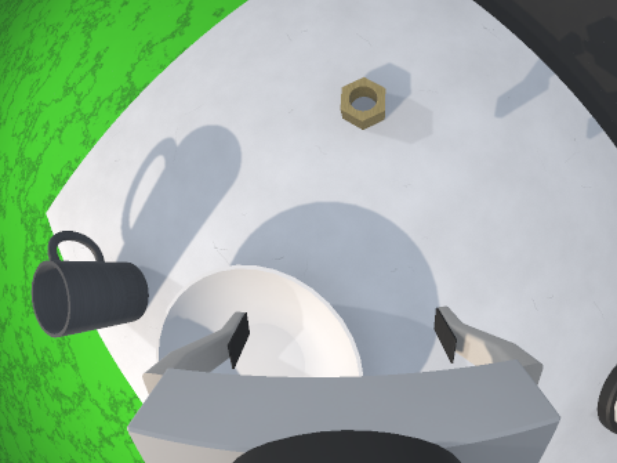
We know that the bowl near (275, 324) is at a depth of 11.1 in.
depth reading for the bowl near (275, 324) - 11.1 in
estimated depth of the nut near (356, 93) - 11 in
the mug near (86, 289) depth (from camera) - 9.1 in
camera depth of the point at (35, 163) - 47.4 in
